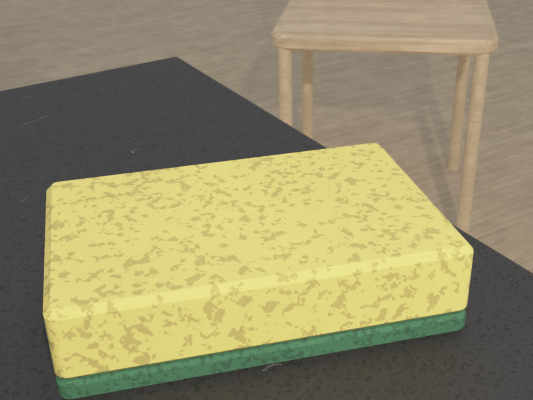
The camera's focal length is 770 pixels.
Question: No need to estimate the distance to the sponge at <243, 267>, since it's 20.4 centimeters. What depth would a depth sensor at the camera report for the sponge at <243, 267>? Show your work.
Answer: Distance from the camera ~ 20.4 cm (given)
So the depth is 20.4 cm.
